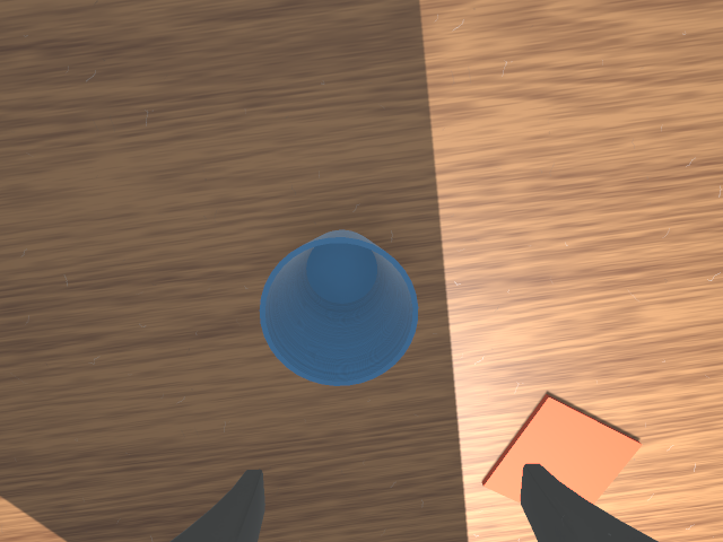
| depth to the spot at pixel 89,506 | 37 cm |
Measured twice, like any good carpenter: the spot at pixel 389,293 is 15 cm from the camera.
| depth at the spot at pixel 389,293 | 15 cm |
